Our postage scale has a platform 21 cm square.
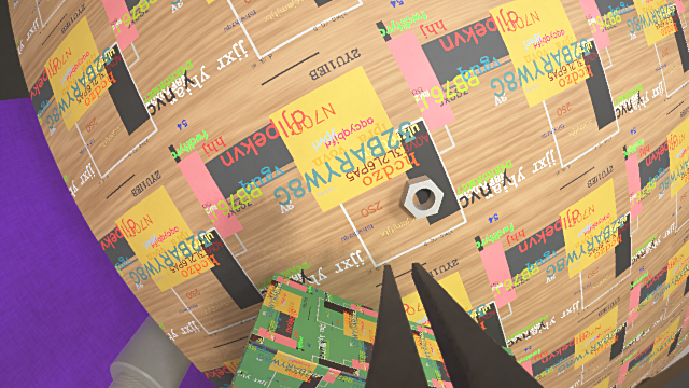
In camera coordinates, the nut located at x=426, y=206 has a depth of 22 cm.
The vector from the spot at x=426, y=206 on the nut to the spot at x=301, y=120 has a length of 11 cm.
